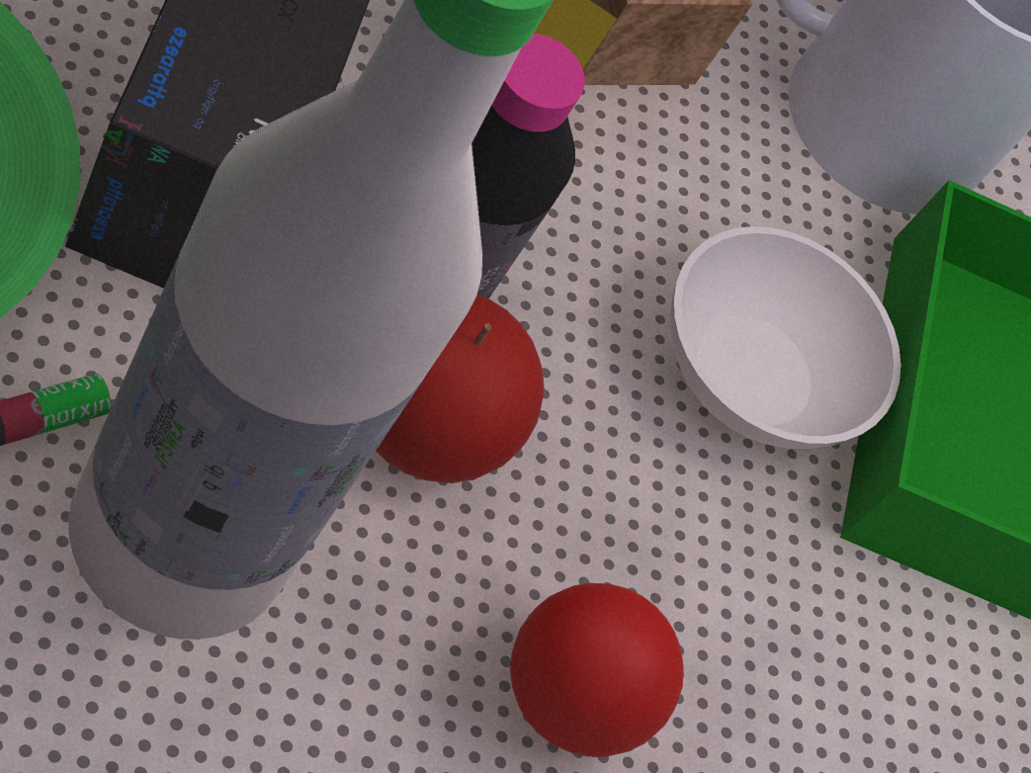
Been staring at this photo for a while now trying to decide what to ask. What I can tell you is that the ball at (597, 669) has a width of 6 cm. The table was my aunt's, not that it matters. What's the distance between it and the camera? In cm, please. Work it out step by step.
Real span = 6.0 cm (given)
Edge pixels: (510, 670), (683, 670)
Span in pixels = 683 − 510 = 173 px
Focal length ≈ 2210 px
Distance from the camera = focal length × real span ÷ span in pixels = 2210 × 6.0 ÷ 173 = 76.6 cm
